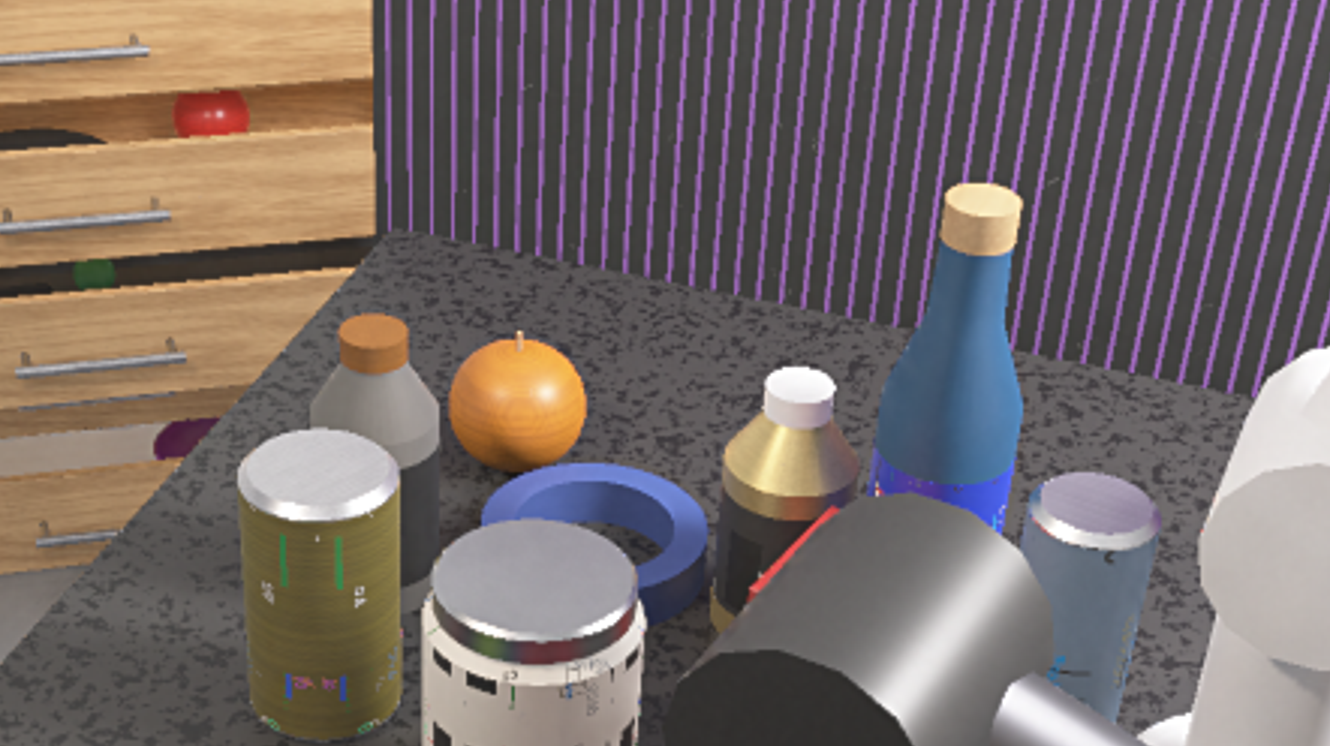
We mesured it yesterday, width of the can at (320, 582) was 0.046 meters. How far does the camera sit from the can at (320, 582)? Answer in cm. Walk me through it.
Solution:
Actual size = 4.6 cm (given)
Edge pixels: (245, 586), (398, 586)
Apparent size = 398 - 245 = 153 px
Focal length ~ 2330 px
Distance from the camera = focal length * actual size / apparent size = 2330 * 4.6 / 153 = 70.1 cm
